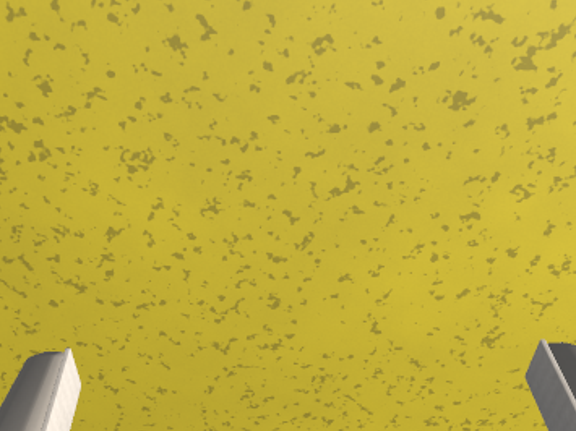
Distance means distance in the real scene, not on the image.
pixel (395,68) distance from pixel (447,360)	121 mm
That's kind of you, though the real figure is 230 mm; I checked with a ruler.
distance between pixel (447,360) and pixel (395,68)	230 mm
